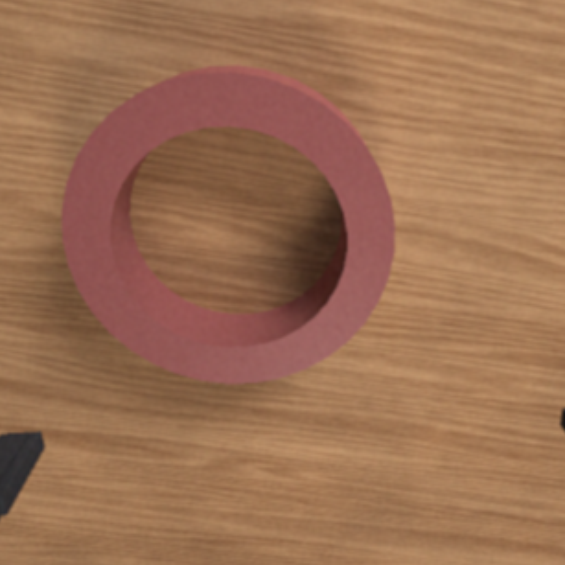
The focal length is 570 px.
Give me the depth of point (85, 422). 9.6 inches
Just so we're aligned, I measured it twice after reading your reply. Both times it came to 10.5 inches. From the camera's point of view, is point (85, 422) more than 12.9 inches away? No
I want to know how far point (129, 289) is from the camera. 8.2 inches
